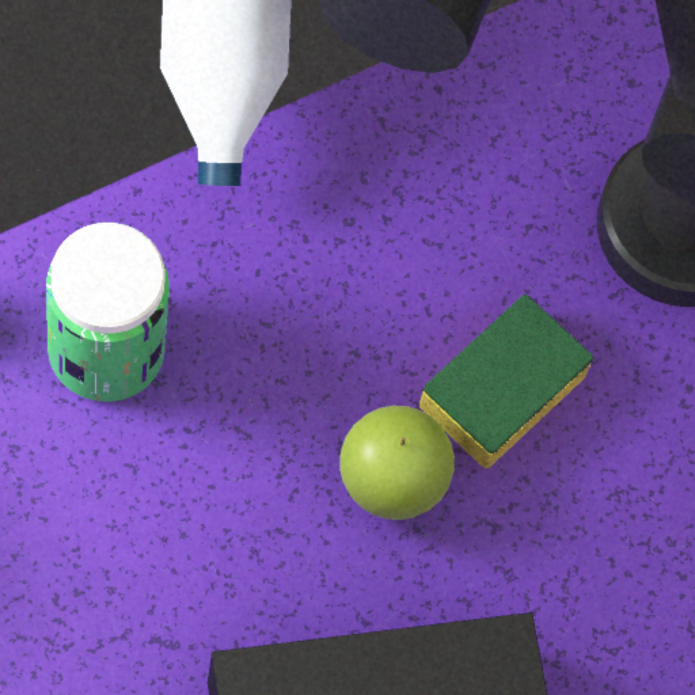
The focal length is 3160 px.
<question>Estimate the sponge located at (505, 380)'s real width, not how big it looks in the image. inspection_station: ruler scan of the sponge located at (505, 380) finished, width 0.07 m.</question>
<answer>From what you told me, 0.07 m.</answer>
